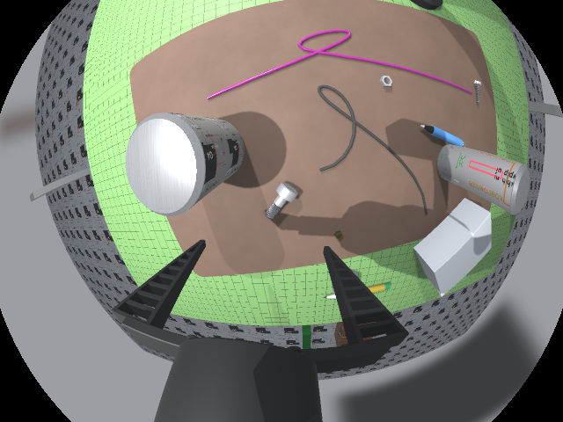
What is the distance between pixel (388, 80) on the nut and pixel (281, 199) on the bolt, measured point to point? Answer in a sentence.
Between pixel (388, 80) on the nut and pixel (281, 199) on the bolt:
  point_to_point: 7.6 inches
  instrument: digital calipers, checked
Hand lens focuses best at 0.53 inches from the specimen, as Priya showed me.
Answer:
I get 7.6 inches.
